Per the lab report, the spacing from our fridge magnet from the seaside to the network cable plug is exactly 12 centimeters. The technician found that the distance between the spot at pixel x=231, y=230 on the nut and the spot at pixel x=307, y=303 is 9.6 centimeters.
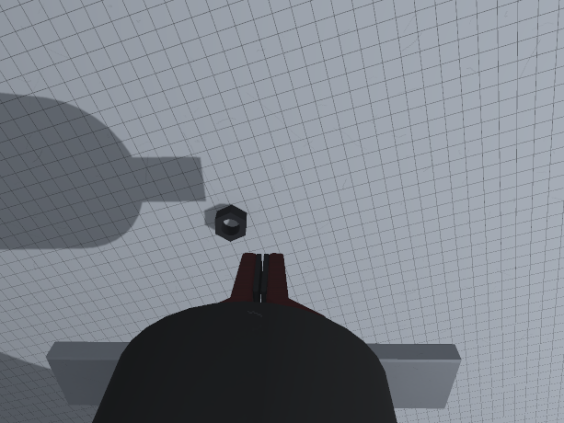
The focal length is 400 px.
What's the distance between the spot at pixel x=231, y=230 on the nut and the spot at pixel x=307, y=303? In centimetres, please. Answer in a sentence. The 3D distance between the spot at pixel x=231, y=230 on the nut and the spot at pixel x=307, y=303 comes to 9.6 centimeters.
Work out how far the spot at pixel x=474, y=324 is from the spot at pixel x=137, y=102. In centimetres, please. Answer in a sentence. The direct distance between the spot at pixel x=474, y=324 and the spot at pixel x=137, y=102 works out to 31.7 centimeters.
